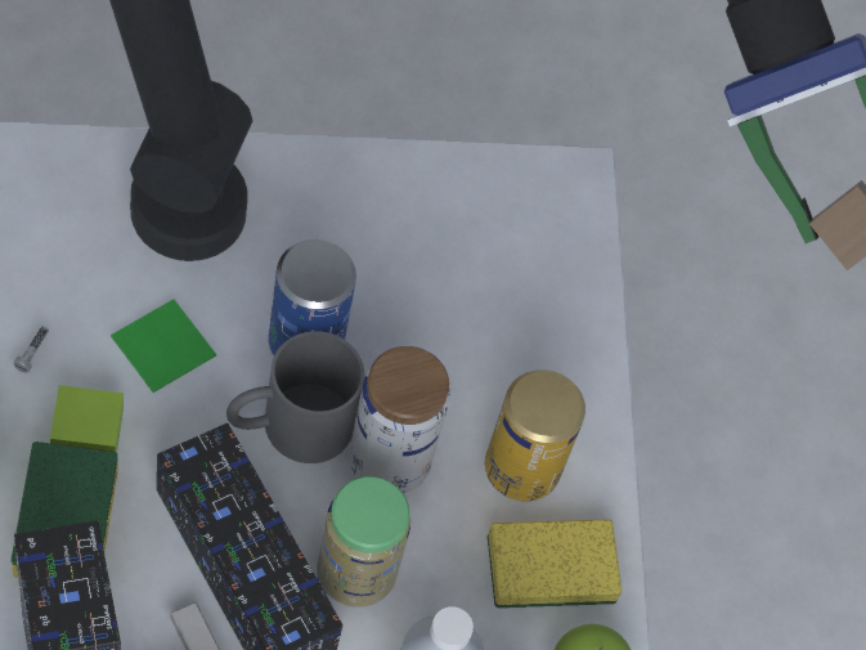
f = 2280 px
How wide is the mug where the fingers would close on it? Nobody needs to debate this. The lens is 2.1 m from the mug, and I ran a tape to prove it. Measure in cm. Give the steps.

Distance from the camera ~ 210.0 cm (your figure)
Edge pixels: (270, 372), (355, 421)
Span in pixels = sqrt((355 - 270)**2 + (421 - 372)**2) = 98 px
Physical span = distance from the camera * span in pixels / focal length = 210.0 * 98 / 2280 = 9.0 cm
